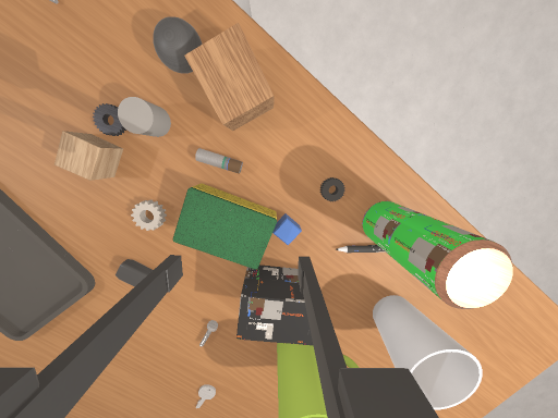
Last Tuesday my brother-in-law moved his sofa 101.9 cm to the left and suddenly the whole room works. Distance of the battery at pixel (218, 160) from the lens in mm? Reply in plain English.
The scene depth at the battery at pixel (218, 160) is 238mm.
